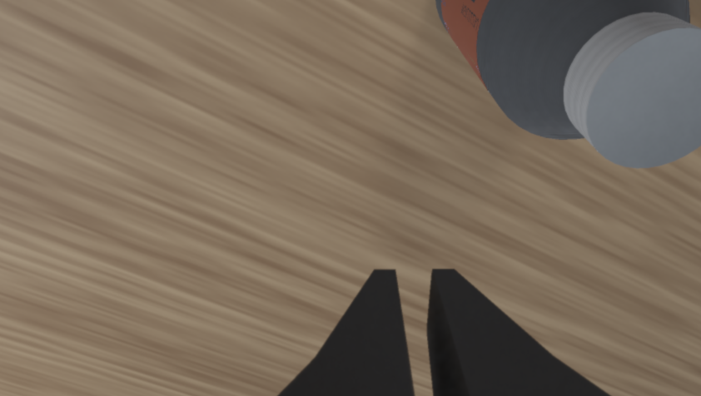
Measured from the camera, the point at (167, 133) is 244 millimetres away.
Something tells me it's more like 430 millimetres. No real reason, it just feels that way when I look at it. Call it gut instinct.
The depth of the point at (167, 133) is 244 millimetres.
